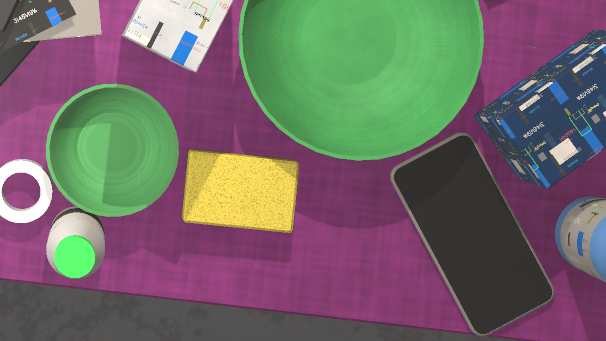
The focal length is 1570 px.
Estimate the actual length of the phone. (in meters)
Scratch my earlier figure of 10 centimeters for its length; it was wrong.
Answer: 0.16 m
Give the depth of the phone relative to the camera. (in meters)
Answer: 1.29 m
